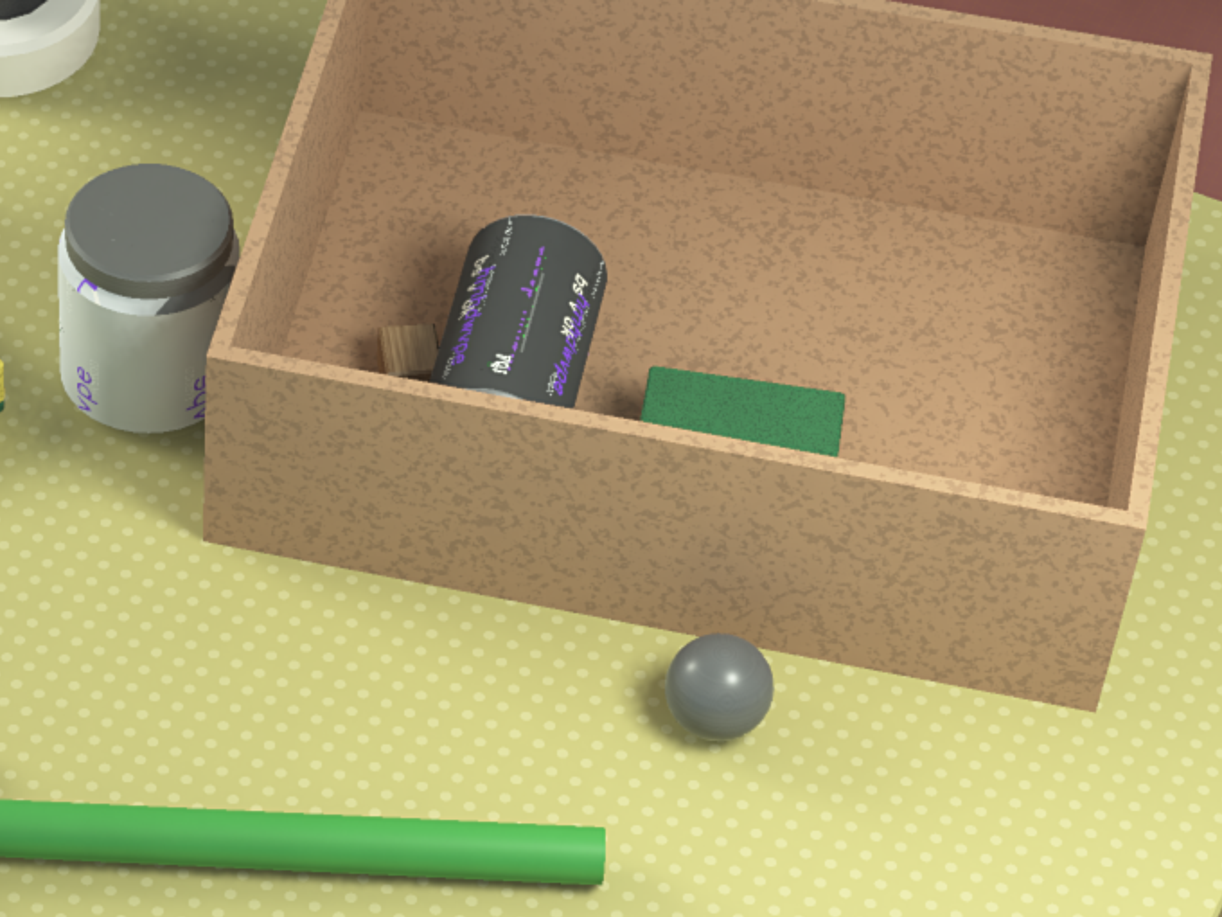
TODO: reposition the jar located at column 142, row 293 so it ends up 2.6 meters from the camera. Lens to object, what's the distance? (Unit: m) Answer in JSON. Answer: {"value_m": 1.9}
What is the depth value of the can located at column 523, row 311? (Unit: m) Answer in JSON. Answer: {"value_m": 1.9}
